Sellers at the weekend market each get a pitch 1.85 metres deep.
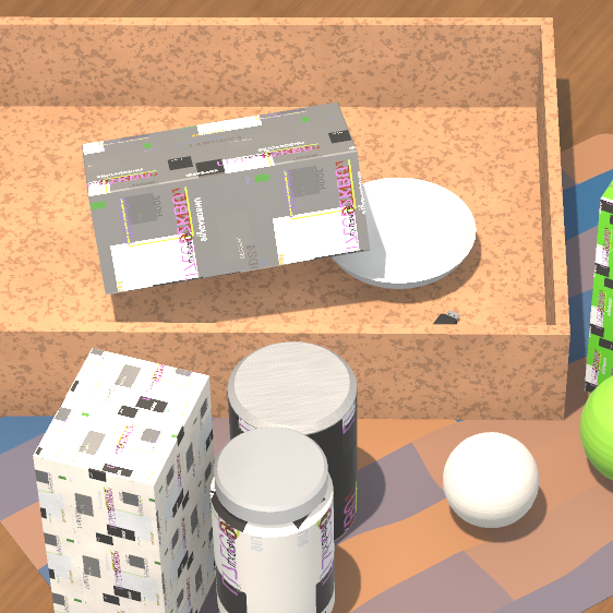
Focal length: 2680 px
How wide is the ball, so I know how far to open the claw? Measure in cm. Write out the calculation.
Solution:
Depth ~ 156.5 cm
Edge pixels: (443, 479), (538, 479)
Size in pixels = 538 - 443 = 95 px
Actual size = depth * size in pixels / focal length = 156.5 * 95 / 2680 = 5.5 cm
